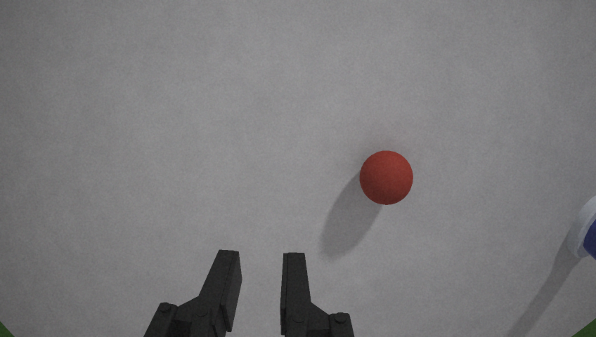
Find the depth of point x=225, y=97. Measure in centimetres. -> About 20.8 cm
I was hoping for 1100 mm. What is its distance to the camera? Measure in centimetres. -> About 20.8 cm
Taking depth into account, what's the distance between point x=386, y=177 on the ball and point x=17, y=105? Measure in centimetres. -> About 35.1 cm
